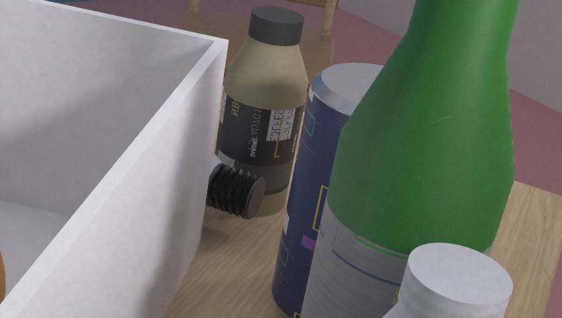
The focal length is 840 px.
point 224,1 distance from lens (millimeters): 4104
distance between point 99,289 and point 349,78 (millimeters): 162
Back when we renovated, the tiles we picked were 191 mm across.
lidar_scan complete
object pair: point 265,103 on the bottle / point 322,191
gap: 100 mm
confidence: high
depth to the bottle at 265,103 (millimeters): 445
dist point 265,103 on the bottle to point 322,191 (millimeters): 100
